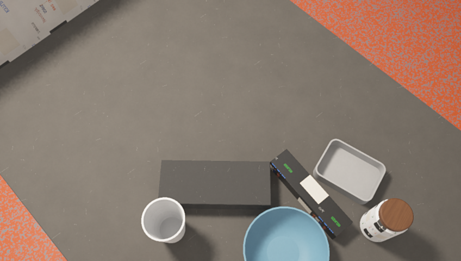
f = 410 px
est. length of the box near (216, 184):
22.3 centimeters
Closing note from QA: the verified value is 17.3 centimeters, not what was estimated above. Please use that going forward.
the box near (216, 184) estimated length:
17.3 centimeters
